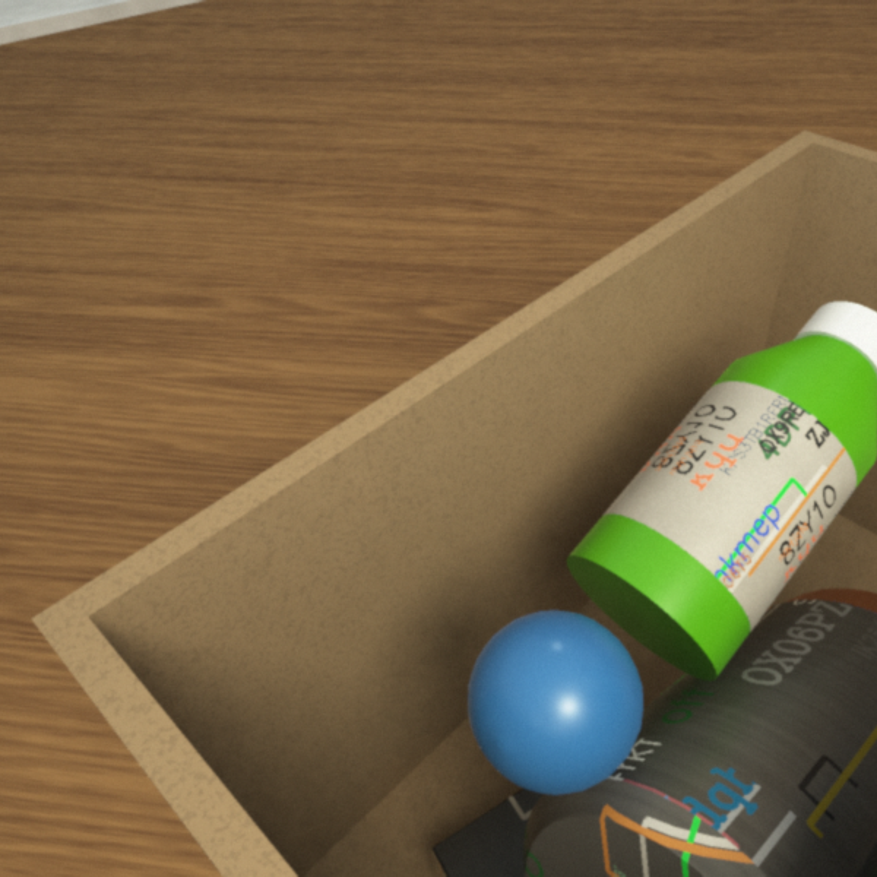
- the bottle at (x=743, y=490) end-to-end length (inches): 5
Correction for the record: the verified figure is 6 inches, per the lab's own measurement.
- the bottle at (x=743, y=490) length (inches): 6
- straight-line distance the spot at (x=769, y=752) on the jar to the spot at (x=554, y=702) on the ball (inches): 3
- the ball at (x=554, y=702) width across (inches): 2
